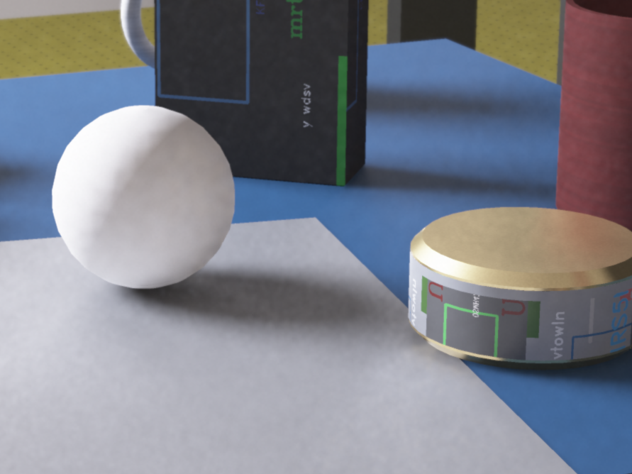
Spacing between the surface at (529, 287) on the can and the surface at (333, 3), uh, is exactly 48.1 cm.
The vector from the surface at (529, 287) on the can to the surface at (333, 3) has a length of 48.1 cm.
